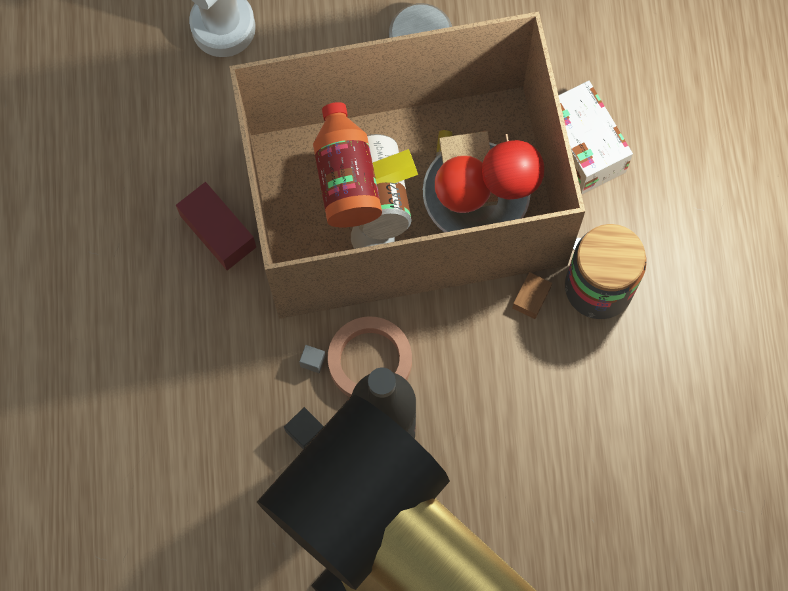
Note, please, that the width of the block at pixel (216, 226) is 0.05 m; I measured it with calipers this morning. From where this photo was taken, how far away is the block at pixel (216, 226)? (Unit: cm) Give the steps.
Real size = 5.0 cm, as given
Edge pixels: (200, 239), (232, 212)
Size in pixels = sqrt((232 - 200)**2 + (239 - 212)**2) = 42 px
Focal length ~ 1640 px
Depth = focal length * real size / size in pixels = 1640 * 5.0 / 42 = 195.2 cm
